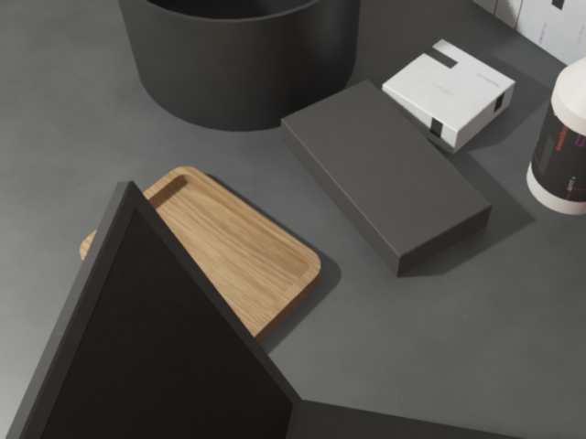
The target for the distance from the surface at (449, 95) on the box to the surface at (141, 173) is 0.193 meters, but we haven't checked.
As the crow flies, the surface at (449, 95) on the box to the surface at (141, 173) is 0.251 meters.
